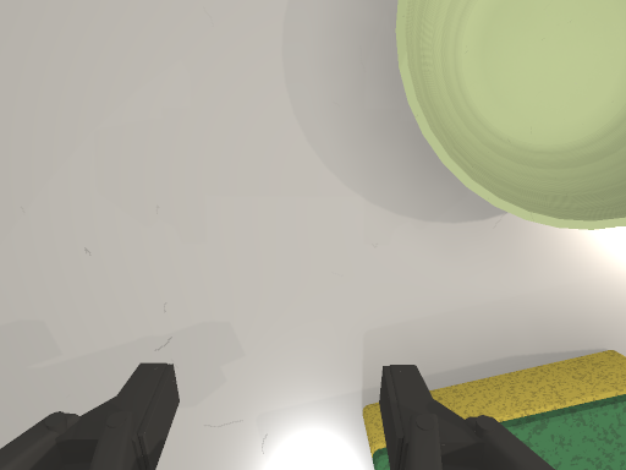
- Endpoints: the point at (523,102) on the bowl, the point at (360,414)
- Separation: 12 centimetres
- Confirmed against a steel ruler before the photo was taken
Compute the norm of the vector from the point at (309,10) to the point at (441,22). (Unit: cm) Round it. ~4 centimetres.
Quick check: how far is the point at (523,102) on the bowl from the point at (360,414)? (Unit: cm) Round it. 12 centimetres.
